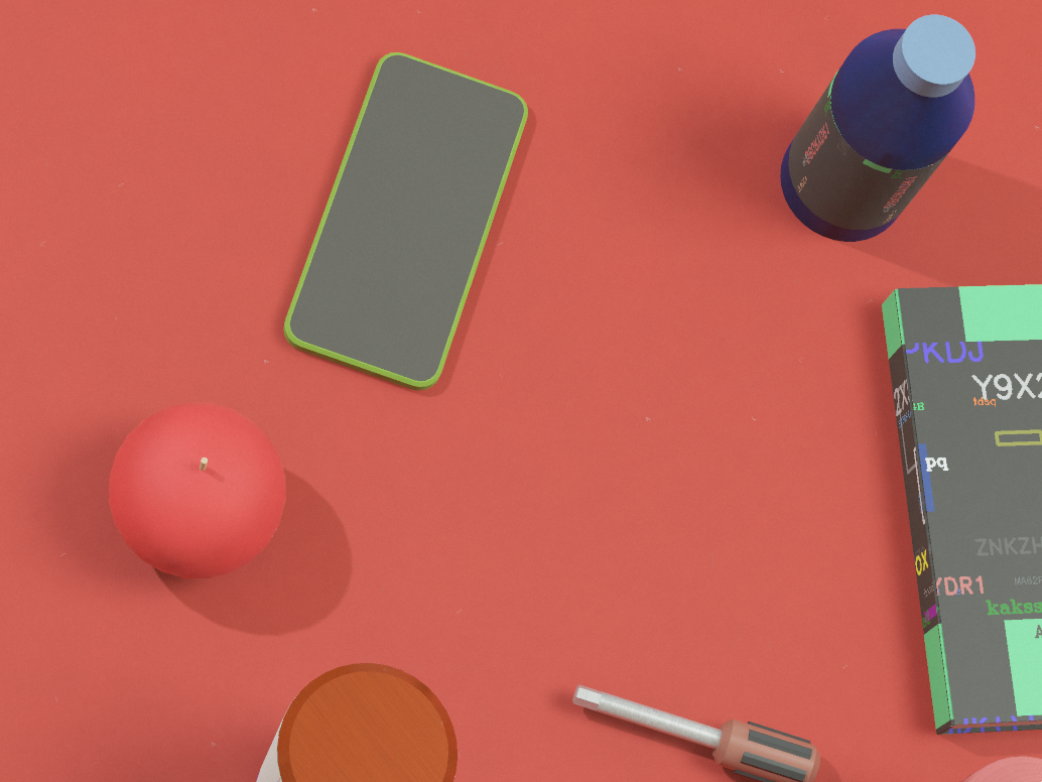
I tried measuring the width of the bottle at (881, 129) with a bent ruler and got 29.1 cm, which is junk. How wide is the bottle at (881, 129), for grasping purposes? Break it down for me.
Depth ≈ 120.4 cm
Opposite edges: (829, 85), (937, 166)
Apparent size = √((937 - 829)² + (166 - 85)²) = 135 px
Focal length ≈ 2940 px
True size = depth × apparent size / focal length = 120.4 × 135 / 2940 = 5.5 cm
